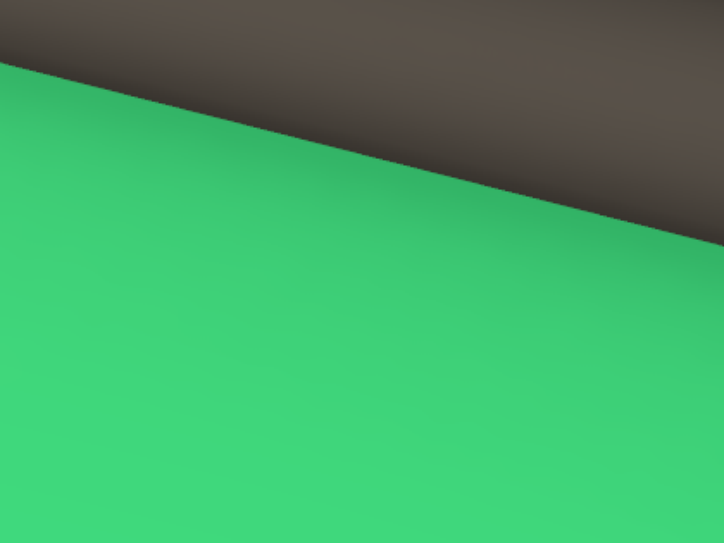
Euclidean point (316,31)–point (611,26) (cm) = 2.9
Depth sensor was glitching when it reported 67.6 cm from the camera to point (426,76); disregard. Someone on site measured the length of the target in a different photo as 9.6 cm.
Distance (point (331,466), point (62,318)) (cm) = 3.3
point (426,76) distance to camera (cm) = 21.7
